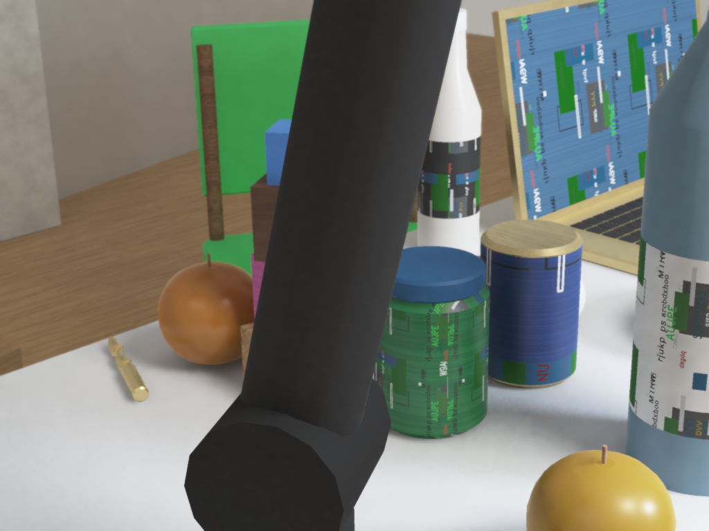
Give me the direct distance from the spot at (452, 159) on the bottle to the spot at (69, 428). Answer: about 44.9cm
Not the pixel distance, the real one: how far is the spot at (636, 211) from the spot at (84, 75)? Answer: about 306.8cm
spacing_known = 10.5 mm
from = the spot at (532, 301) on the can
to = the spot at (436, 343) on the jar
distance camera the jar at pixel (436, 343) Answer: about 77.1cm
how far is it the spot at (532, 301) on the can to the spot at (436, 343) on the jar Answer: I think there's been a mix-up: it looks like 10.5cm, not 10.5 mm.
